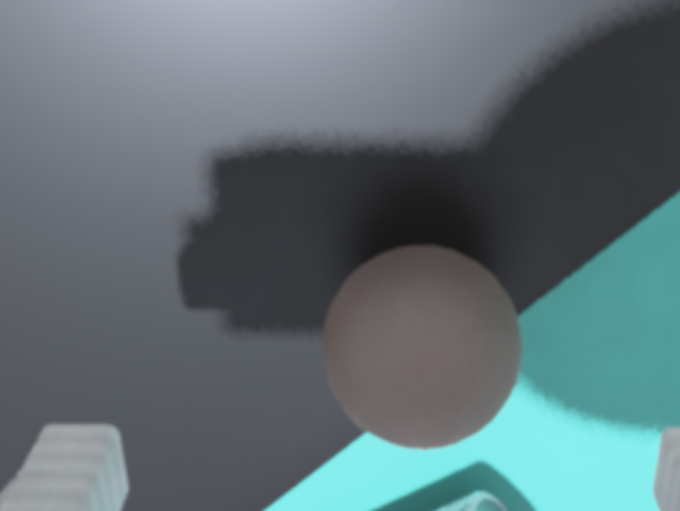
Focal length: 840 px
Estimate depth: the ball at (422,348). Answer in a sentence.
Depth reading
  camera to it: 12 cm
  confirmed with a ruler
That's given as 12 cm.
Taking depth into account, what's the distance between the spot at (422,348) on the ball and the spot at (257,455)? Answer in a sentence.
I get 6.5 cm.
